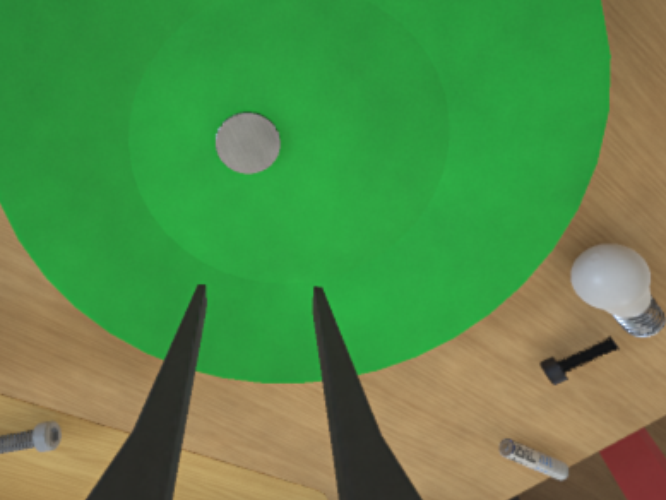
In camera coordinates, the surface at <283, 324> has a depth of 23.3 centimeters.
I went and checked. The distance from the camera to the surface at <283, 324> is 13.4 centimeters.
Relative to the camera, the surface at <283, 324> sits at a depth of 13.4 centimeters.
